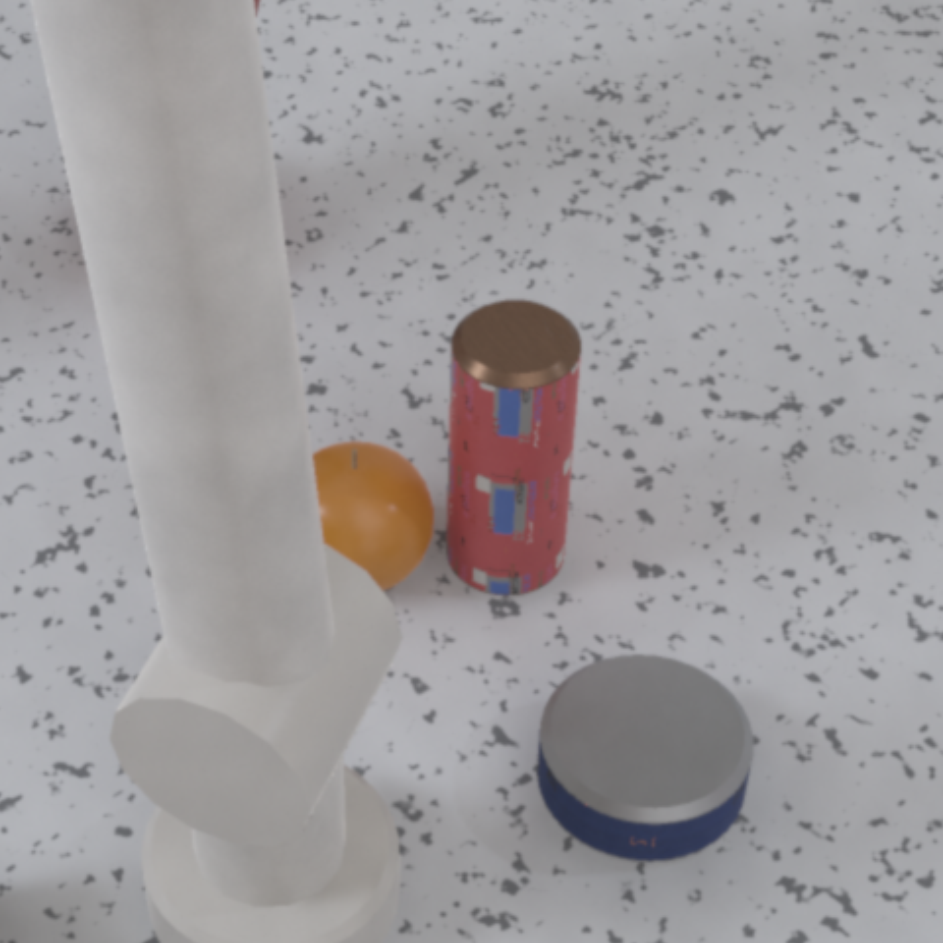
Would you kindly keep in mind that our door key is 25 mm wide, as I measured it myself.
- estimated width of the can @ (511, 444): 51 mm
